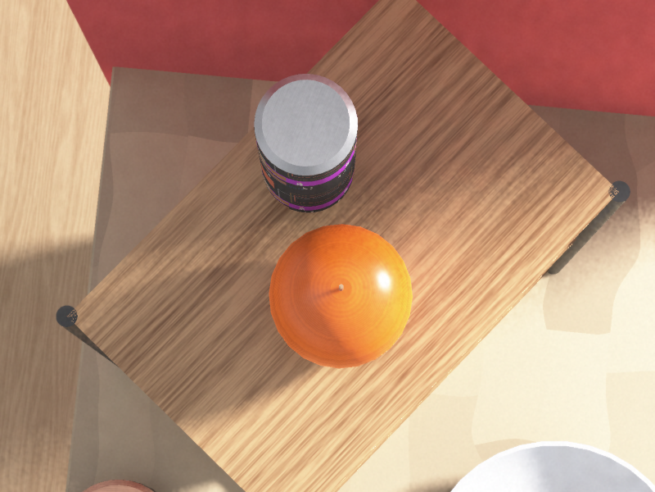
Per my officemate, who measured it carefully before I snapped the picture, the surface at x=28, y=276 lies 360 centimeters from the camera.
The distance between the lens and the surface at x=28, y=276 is 360 centimeters.
